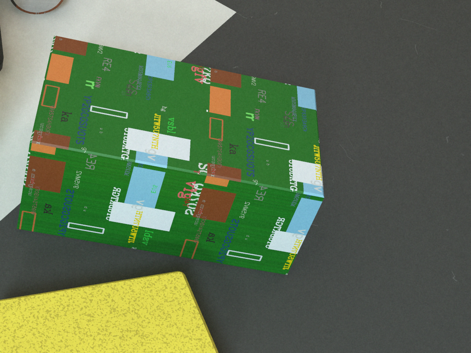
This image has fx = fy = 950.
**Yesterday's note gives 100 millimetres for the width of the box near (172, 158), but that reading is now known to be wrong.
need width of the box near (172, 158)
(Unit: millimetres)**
Just about 133 millimetres.

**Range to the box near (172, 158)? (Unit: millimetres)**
It's about 425 millimetres away.

